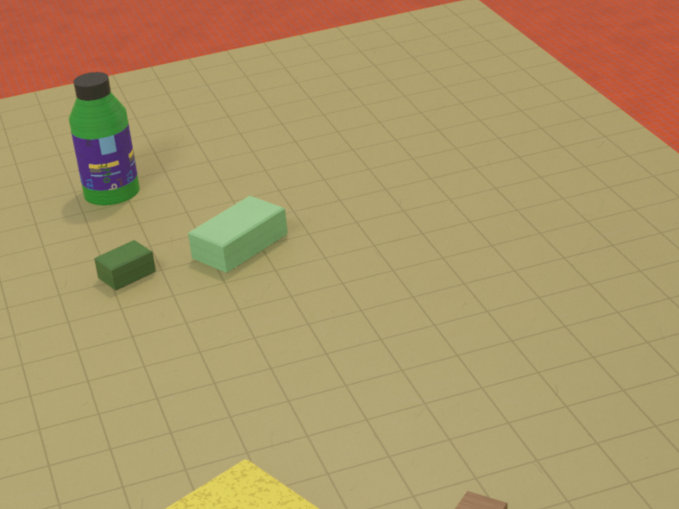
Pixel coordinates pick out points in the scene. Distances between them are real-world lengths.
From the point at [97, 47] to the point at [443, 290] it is 240.9 cm.
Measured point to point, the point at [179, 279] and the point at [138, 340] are 8.4 cm apart.
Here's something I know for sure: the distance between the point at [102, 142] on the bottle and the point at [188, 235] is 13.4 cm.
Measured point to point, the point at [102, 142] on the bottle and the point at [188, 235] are 13.4 cm apart.
